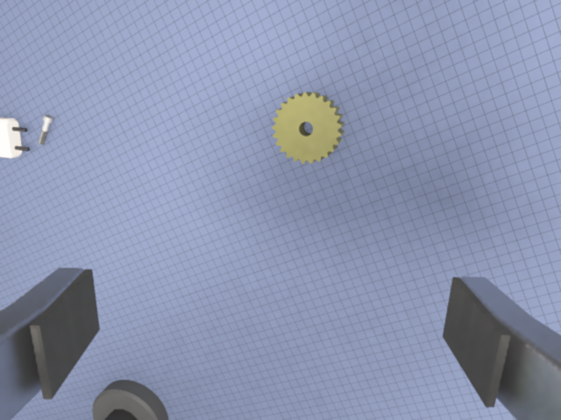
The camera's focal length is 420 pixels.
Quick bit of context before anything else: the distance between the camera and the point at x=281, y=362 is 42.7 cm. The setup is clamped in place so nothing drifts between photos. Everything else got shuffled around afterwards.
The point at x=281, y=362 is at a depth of 42.7 cm.
